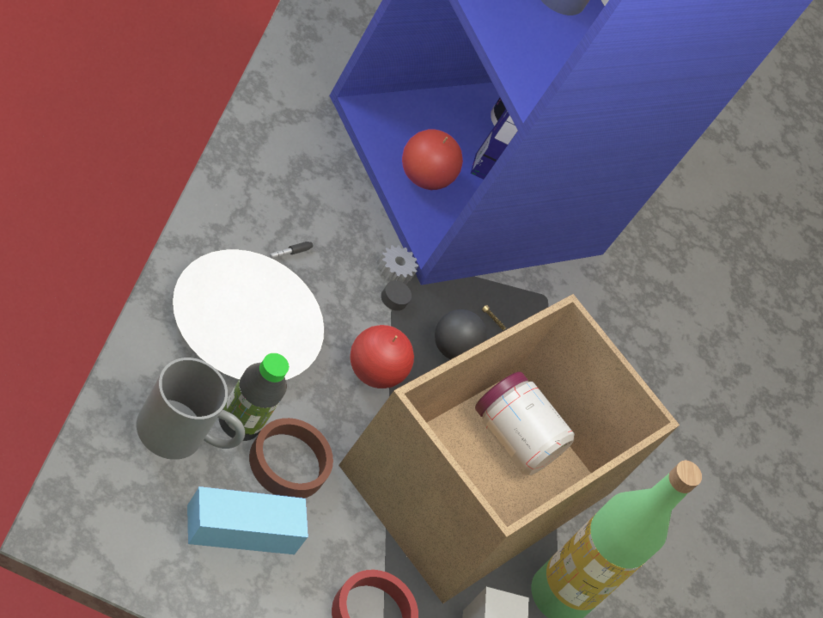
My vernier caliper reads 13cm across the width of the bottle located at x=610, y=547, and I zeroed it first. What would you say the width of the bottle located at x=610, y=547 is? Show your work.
True span ~ 13.0 cm (as stated)
Answer: 13.0 cm
